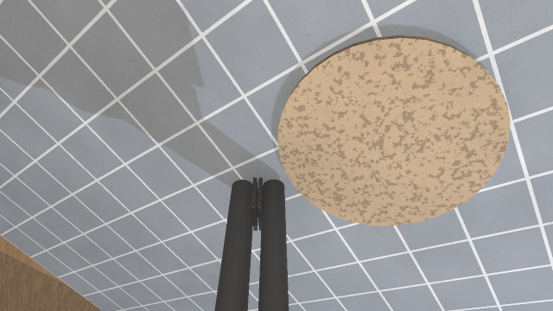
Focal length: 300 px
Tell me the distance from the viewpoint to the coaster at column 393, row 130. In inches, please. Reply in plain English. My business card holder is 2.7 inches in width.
Its depth is about 4.8 inches.

